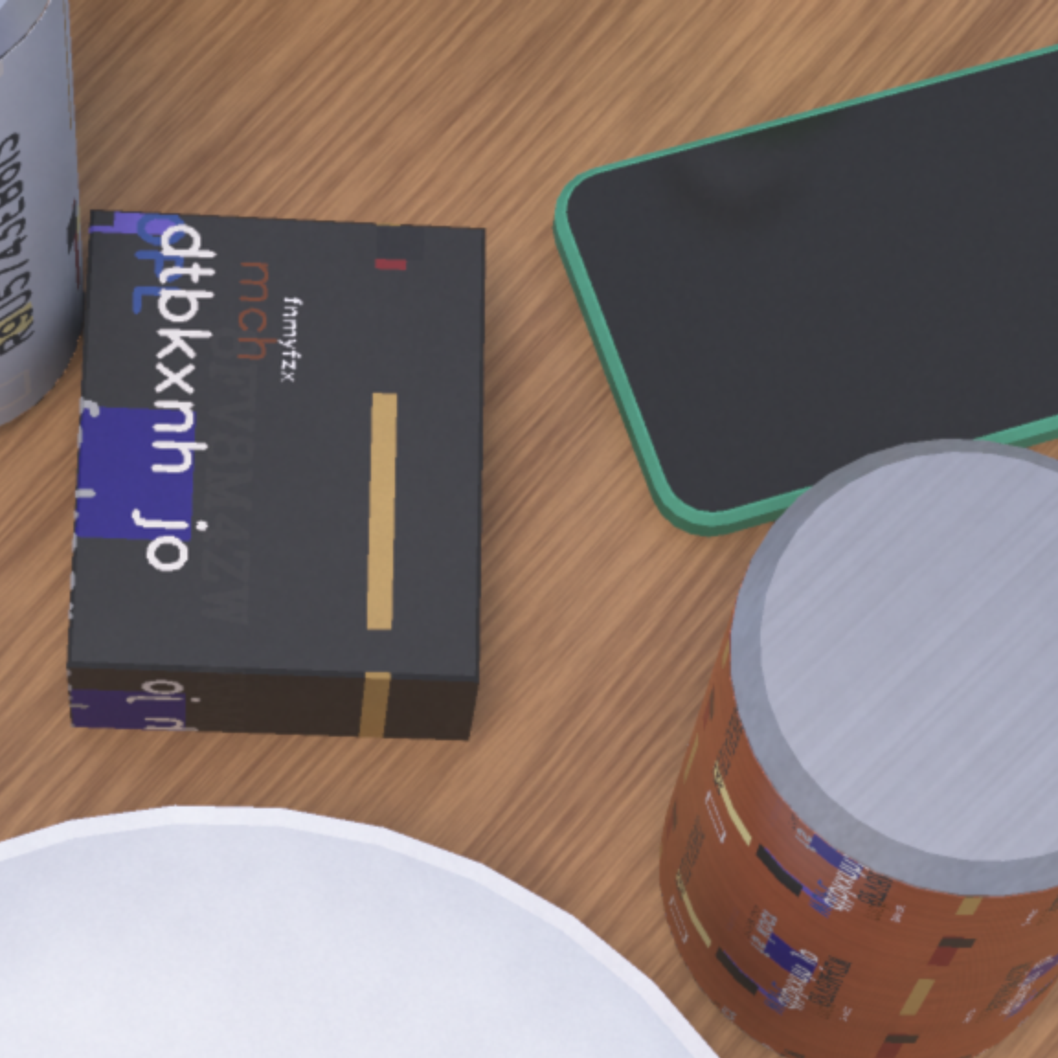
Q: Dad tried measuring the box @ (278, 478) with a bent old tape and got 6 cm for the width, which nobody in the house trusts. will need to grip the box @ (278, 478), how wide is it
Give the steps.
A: Depth: about 70.7 cm
Edges: (77, 468), (482, 482)
Span in the image = sqrt((482 - 77)^2 + (482 - 468)^2) = 405 px
Focal length: about 4150 px
Actual span = depth * span in the image / focal length = 70.7 * 405 / 4150 = 6.9 cm
